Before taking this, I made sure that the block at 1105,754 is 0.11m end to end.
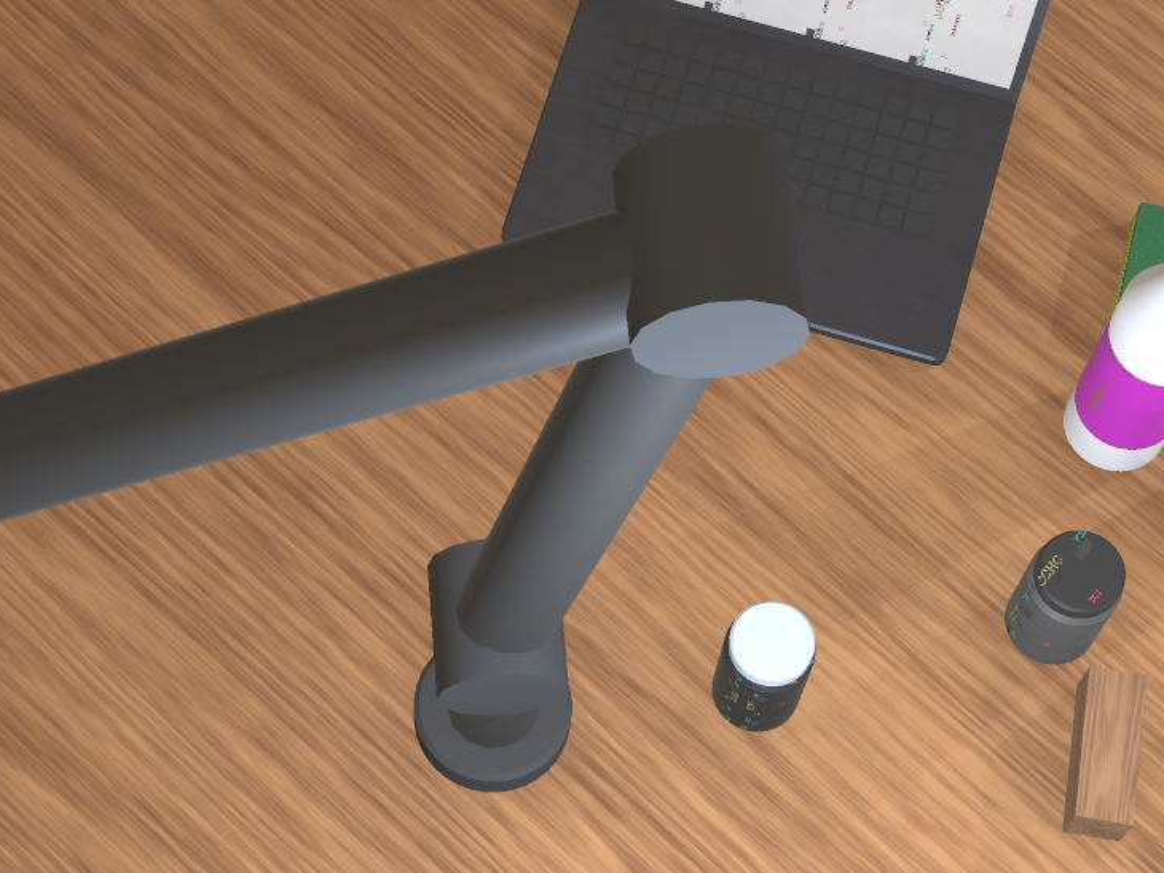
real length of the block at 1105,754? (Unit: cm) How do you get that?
Actual span = 11.0 cm (given)
So the length is 11.0 cm.
